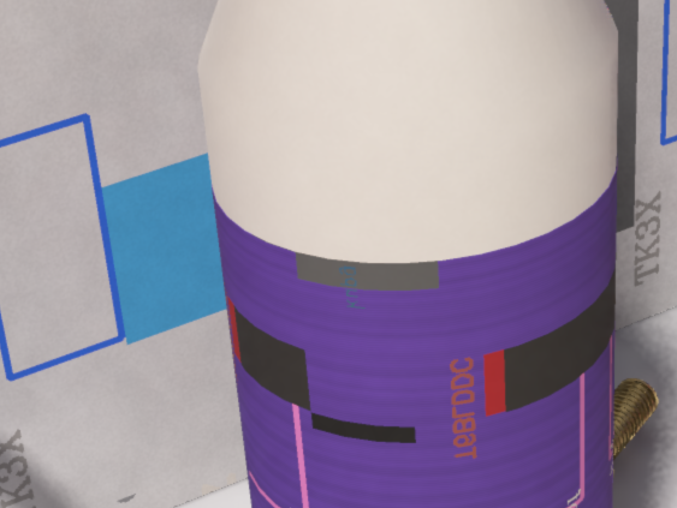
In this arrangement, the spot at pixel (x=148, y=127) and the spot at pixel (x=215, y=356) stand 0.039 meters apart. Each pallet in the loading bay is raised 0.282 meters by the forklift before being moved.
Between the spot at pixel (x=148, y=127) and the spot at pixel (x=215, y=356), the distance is 0.039 meters.
